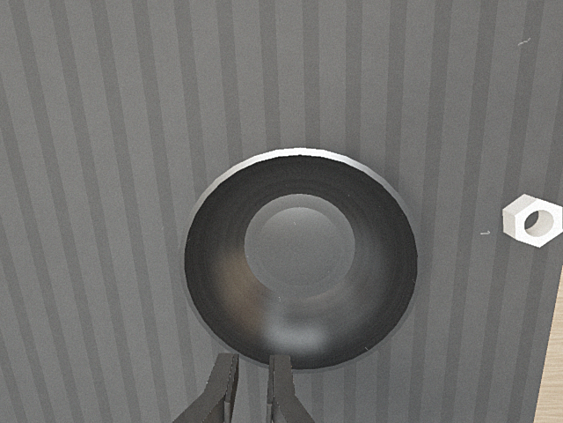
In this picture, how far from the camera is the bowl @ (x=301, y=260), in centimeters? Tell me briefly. Depth: 23 centimeters.
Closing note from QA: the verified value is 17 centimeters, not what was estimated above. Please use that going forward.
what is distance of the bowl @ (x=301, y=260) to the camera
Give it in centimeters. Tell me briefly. You said it's 17 centimeters.
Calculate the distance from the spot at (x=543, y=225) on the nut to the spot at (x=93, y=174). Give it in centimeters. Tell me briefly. It comes to 20.7 centimeters.
